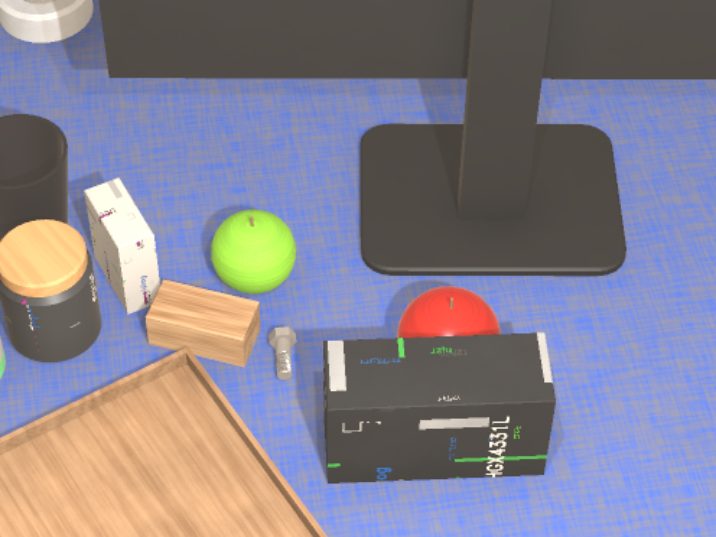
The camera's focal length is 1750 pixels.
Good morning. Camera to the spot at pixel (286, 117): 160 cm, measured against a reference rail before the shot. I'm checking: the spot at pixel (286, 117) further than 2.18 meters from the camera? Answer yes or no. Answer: no
